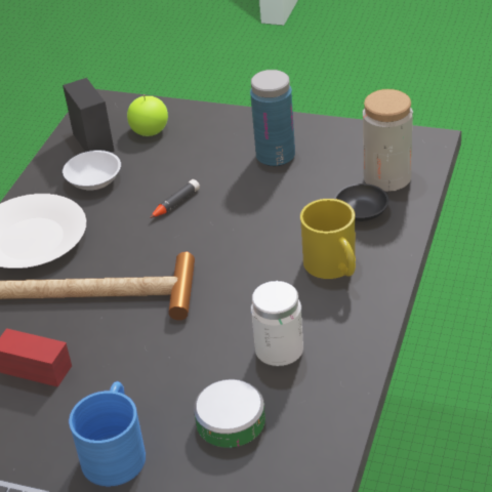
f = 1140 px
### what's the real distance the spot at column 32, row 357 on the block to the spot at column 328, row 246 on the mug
Approx. 42 centimeters

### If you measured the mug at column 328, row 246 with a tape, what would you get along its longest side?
Approx. 11 centimeters

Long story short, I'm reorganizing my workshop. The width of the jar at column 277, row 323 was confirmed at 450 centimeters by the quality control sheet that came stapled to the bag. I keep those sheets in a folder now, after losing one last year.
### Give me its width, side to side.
About 6 centimeters, going by the photo. Is 450 centimeters a typo?

